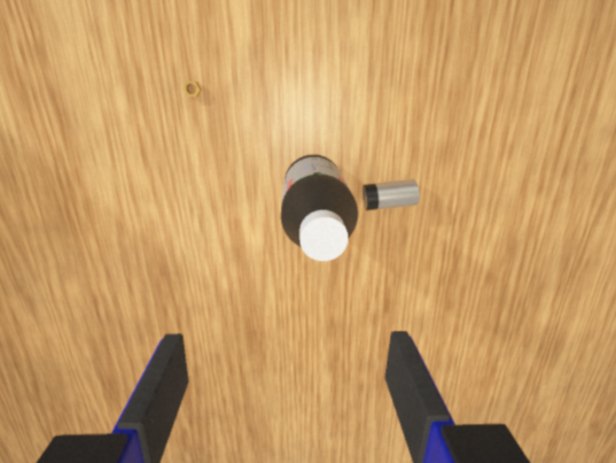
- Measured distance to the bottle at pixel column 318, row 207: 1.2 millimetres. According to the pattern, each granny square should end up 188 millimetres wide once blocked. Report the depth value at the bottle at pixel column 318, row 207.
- 1.2 millimetres can't be right. It looks like about 217 millimetres.
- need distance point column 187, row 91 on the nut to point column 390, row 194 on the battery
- 207 millimetres
